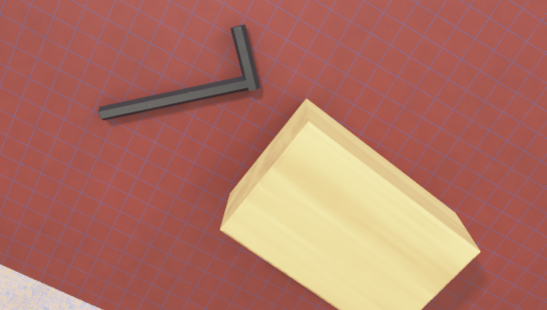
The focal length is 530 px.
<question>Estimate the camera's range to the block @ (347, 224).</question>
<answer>19 cm</answer>
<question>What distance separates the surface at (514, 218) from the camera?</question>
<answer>22 cm</answer>
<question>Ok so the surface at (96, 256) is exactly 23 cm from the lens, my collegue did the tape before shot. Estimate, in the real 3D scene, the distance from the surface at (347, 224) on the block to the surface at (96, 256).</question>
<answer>11 cm</answer>
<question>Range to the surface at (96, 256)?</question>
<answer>23 cm</answer>
